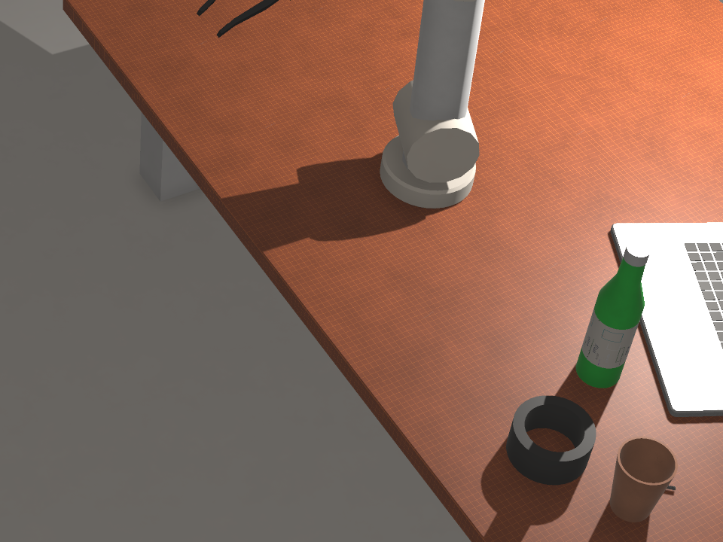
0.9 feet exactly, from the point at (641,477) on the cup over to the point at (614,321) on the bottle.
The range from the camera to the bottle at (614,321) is 9.6 feet.
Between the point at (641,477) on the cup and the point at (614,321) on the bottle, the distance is 0.9 feet.
